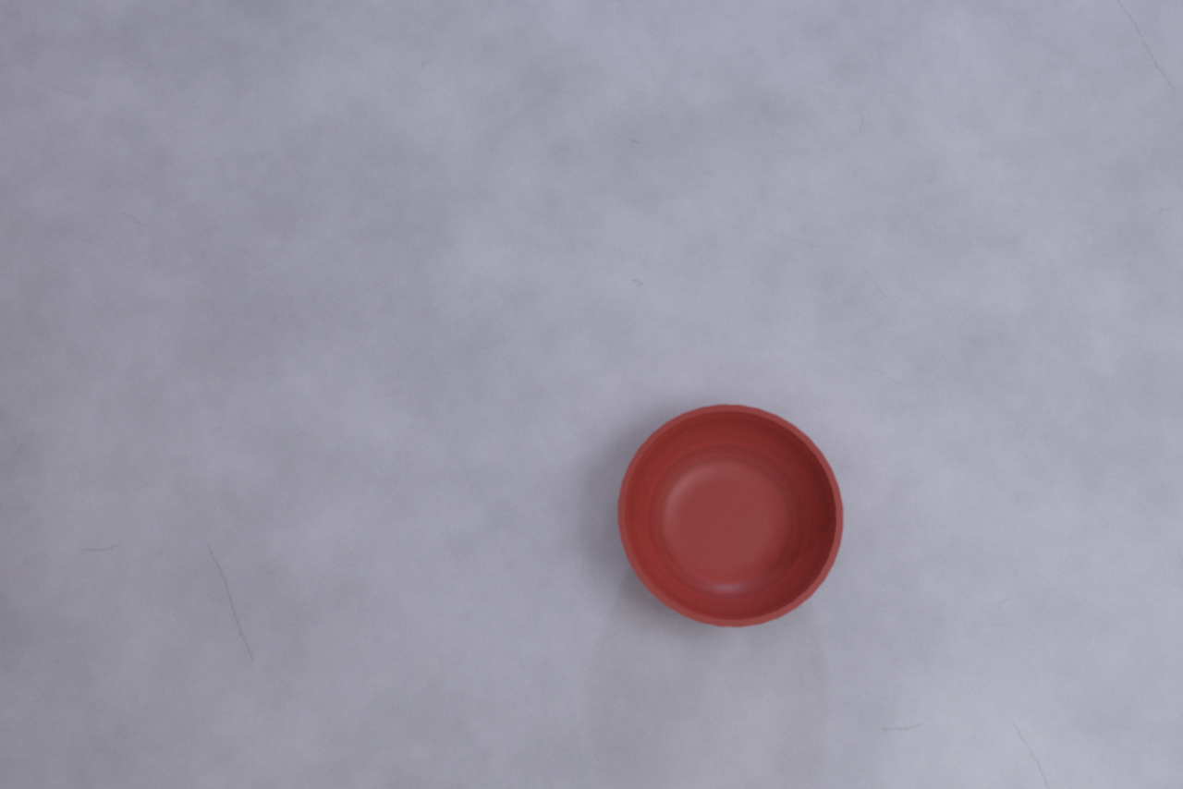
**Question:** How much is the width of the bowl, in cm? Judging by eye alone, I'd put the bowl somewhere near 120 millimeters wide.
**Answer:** About 9.4 cm across.

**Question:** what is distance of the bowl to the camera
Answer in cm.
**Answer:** The depth is 60.4 cm.

